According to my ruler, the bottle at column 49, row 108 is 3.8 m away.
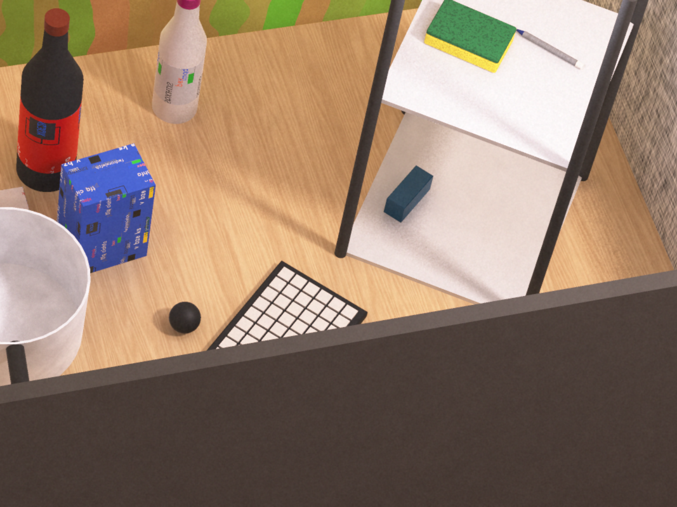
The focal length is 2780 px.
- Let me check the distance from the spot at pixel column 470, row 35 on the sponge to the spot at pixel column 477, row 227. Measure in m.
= 0.39
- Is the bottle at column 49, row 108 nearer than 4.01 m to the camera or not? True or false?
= true
